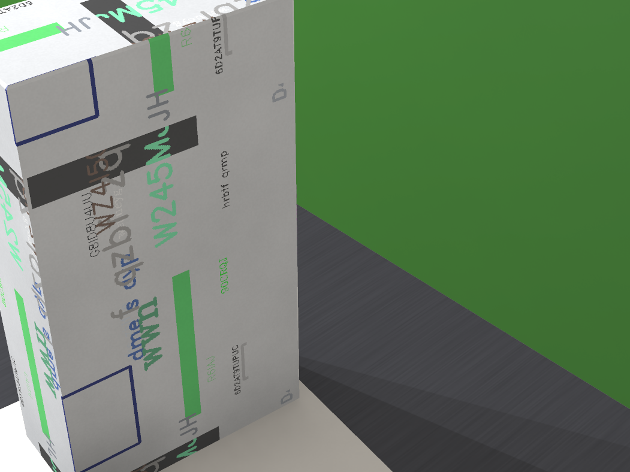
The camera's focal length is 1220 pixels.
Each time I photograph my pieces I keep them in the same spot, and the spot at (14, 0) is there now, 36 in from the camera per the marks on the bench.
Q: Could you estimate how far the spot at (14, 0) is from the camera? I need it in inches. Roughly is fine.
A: That's 36 in.
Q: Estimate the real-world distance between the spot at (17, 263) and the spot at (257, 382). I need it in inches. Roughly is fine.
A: I get 4 in.
